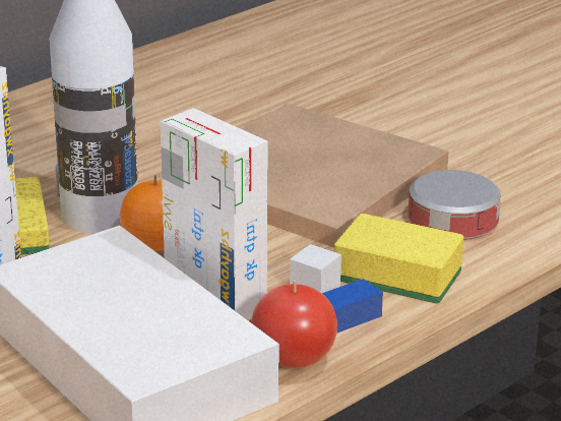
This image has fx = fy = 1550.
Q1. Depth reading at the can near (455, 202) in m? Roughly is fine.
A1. 1.5

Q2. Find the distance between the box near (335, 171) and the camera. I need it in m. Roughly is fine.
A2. 1.5

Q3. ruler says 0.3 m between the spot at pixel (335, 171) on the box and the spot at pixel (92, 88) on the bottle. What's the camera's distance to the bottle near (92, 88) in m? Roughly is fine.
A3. 1.5

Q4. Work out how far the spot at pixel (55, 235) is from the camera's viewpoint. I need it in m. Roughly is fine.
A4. 1.6

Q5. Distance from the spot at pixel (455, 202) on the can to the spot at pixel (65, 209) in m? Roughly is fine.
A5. 0.4

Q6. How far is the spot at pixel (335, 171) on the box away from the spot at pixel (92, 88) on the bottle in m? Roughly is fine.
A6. 0.3

